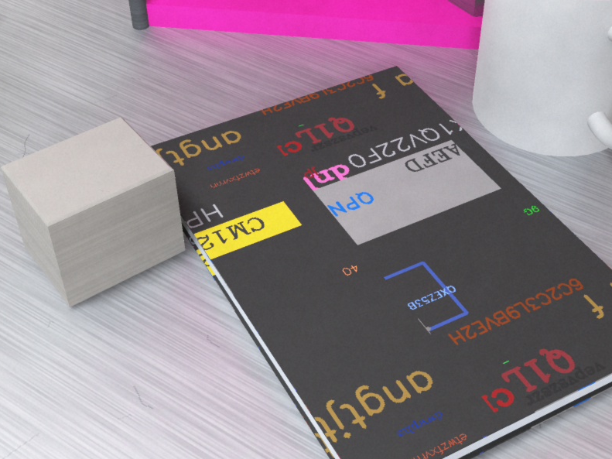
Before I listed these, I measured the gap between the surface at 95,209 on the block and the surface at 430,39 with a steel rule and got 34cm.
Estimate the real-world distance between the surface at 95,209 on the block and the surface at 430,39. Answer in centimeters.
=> 34cm
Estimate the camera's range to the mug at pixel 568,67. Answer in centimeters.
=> approximately 62.8cm
